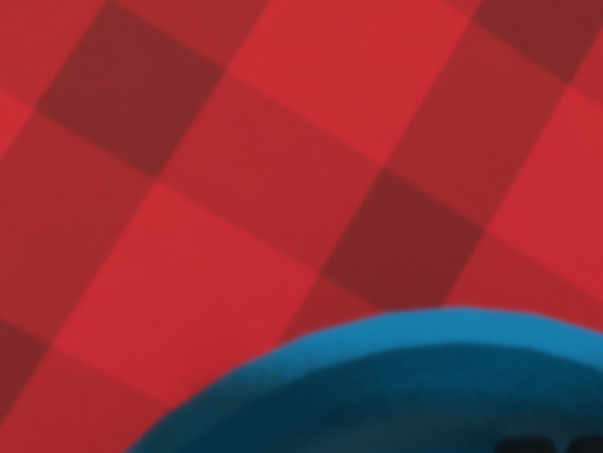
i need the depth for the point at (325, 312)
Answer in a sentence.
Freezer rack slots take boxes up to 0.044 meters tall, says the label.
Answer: The distance from the camera to the point at (325, 312) is 0.088 meters.
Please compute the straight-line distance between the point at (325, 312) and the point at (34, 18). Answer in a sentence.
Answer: Measured point to point, the point at (325, 312) and the point at (34, 18) are 0.039 meters apart.
